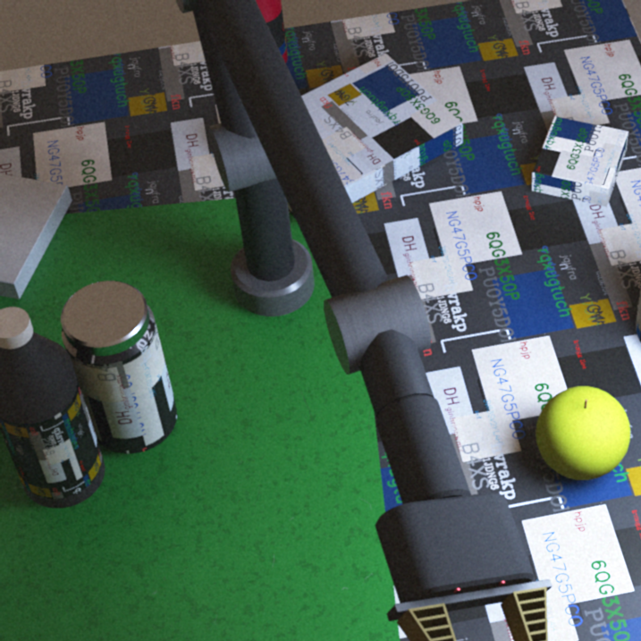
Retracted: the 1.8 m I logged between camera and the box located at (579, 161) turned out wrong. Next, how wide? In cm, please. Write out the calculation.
Distance ≈ 153.9 cm
Edges: (540, 152), (618, 169)
Apparent span = √((618 − 540)² + (169 − 152)²) = 80 px
Focal length ≈ 1590 px
True span = distance × apparent span / focal length = 153.9 × 80 / 1590 = 7.7 cm
